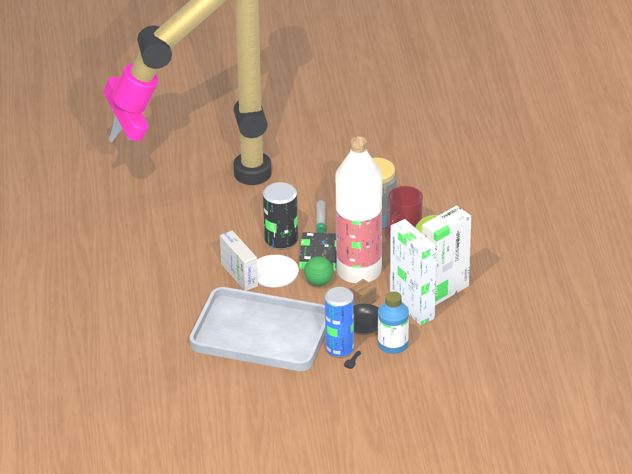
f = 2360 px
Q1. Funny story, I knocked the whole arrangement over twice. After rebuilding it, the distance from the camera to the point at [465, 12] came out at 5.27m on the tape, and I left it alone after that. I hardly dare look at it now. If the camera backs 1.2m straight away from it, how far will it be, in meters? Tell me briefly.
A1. Going by the figure you gave, it's 6.47m.

